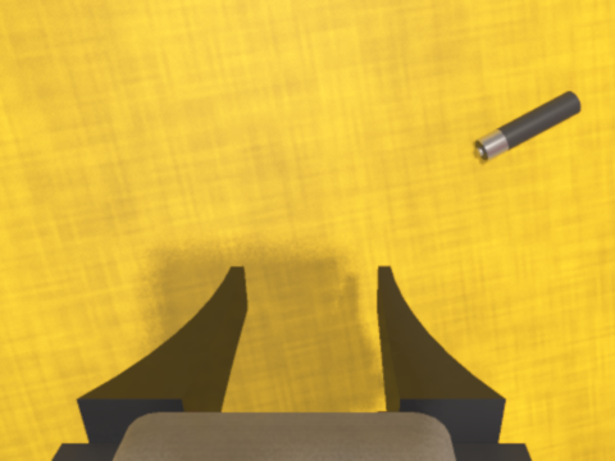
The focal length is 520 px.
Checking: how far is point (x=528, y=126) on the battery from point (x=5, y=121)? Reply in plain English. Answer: Looks like 203 mm.
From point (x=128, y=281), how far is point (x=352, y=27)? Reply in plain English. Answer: That's roughly 137 mm.
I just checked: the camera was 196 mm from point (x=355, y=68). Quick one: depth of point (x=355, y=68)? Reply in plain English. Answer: According to the information above, 196 mm.
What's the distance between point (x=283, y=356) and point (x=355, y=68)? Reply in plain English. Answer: It comes to 120 mm.
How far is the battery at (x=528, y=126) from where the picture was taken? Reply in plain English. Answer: The camera is 195 mm from the battery at (x=528, y=126).
